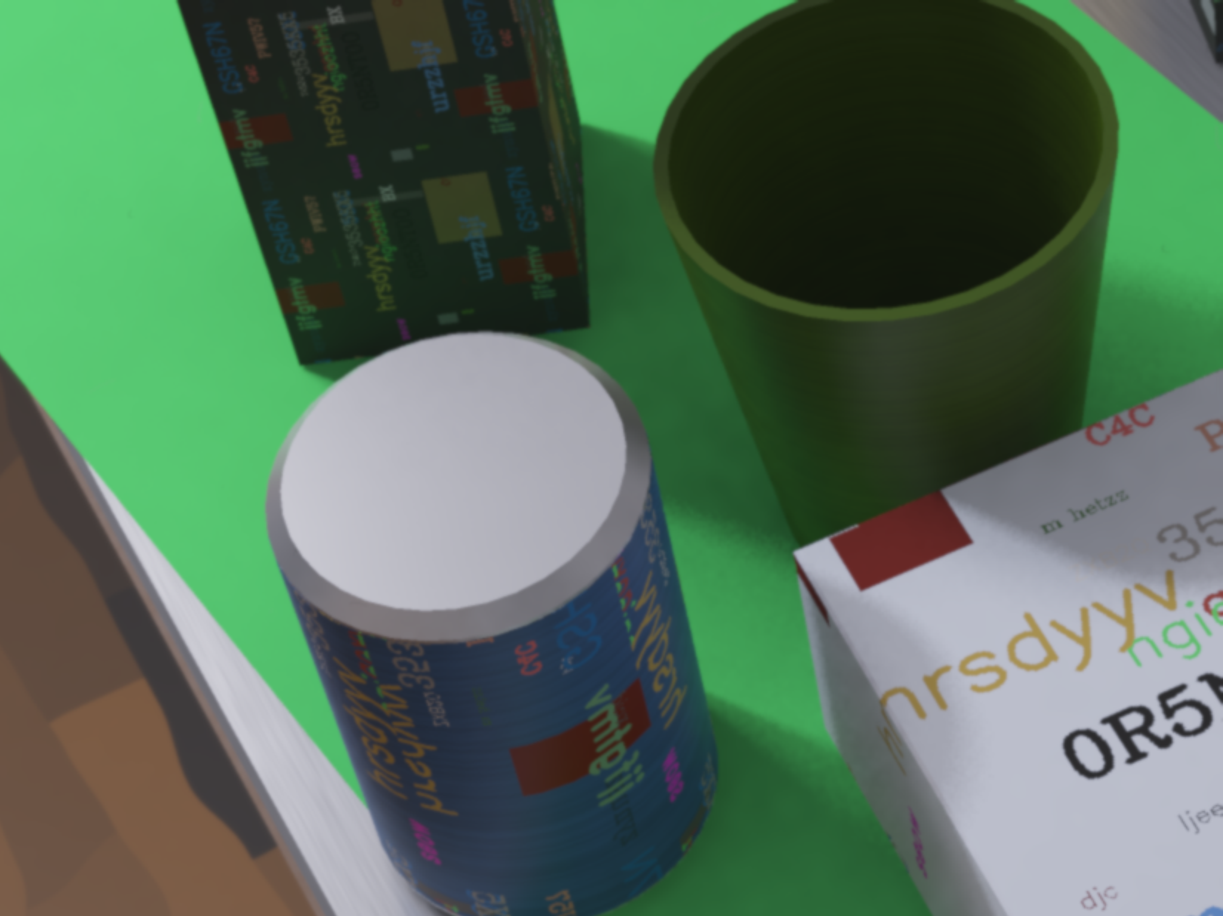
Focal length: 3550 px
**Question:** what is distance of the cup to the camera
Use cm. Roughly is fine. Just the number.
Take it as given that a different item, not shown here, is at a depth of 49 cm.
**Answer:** 77

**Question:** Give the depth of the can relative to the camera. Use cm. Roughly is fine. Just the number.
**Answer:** 65

